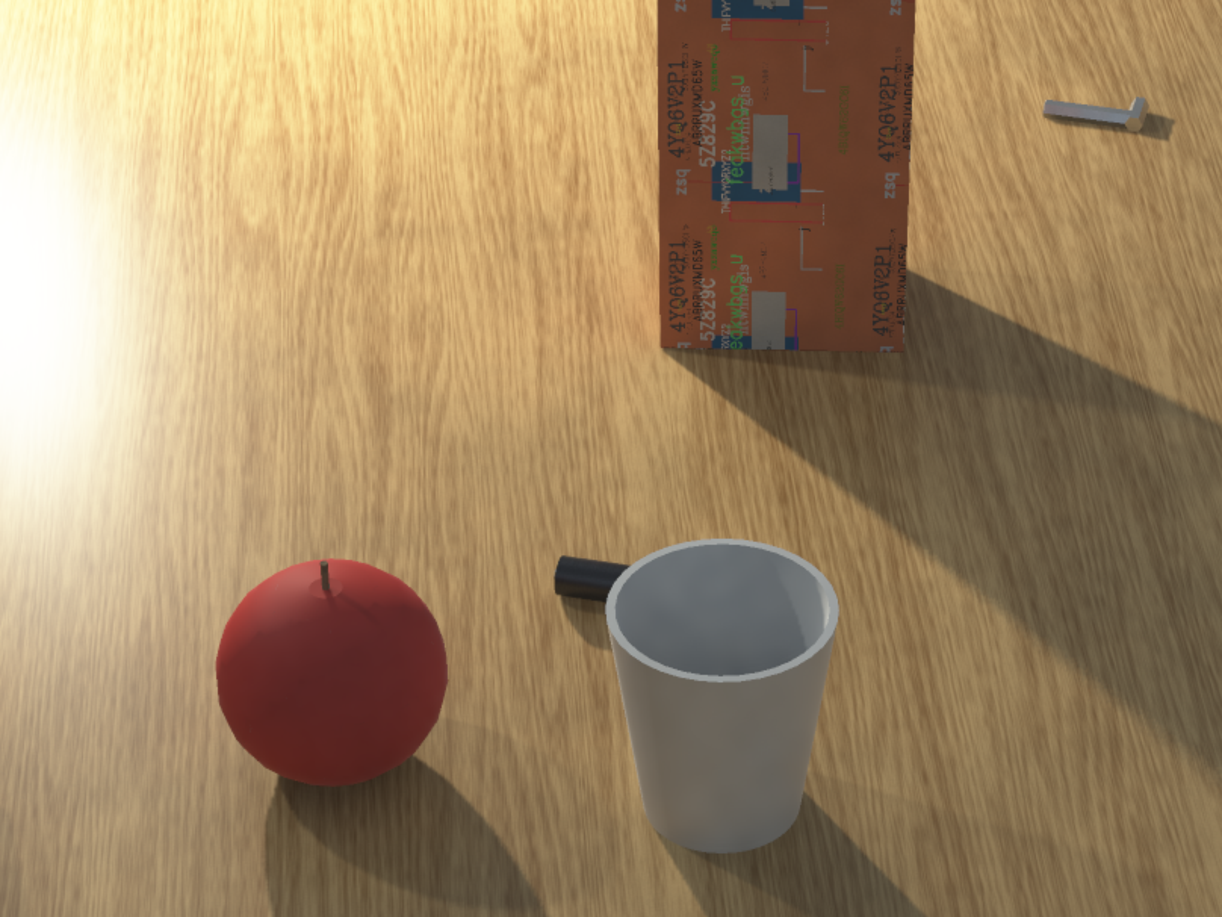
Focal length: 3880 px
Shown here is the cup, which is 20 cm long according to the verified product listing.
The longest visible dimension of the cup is 20 cm.
